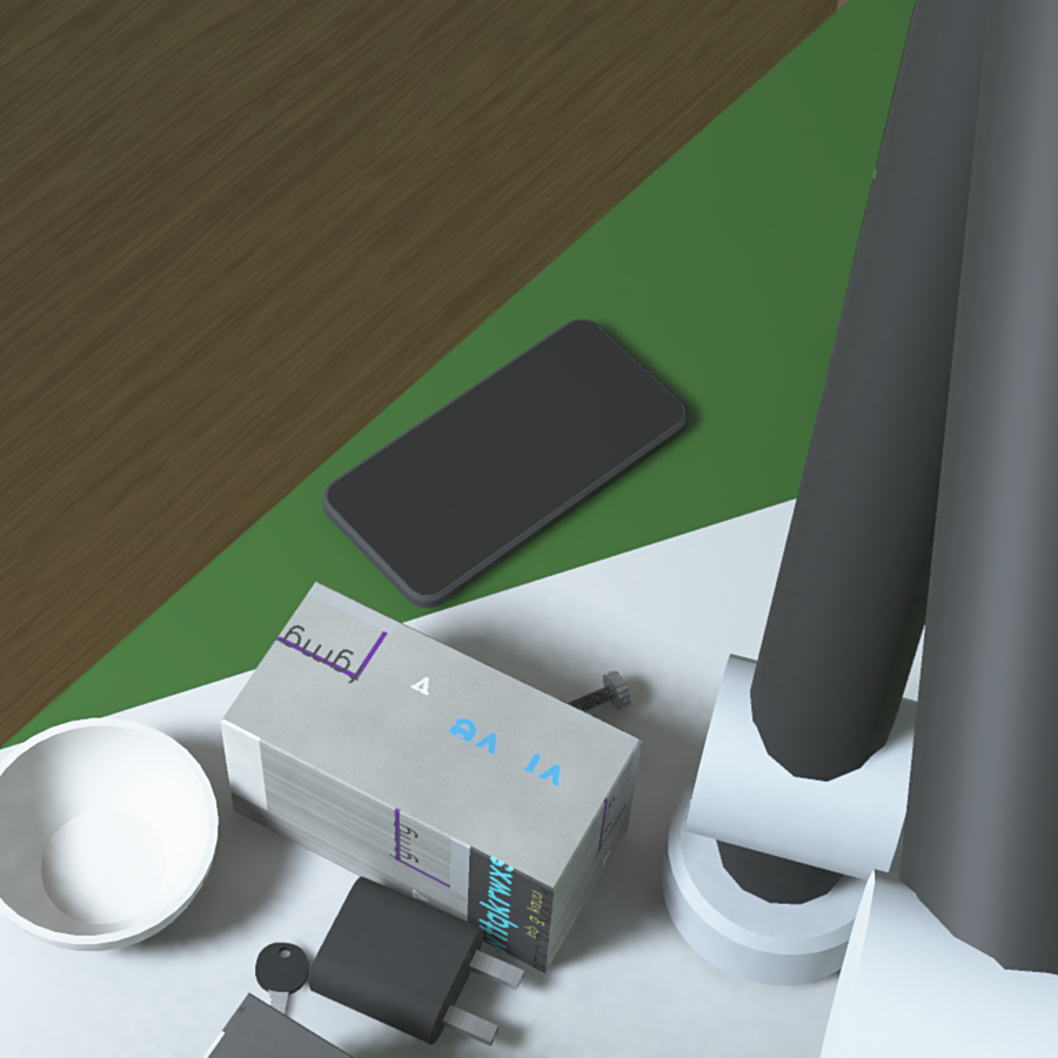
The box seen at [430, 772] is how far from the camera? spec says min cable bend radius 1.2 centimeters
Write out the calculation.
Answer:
True span ~ 9.0 cm
Edge pixels: (369, 879), (482, 662)
Apparent span = sqrt((482 - 369)**2 + (879 - 662)**2) = 245 px
Focal length ~ 2390 px
Depth = focal length * true span / apparent span = 2390 * 9.0 / 245 = 87.8 cm
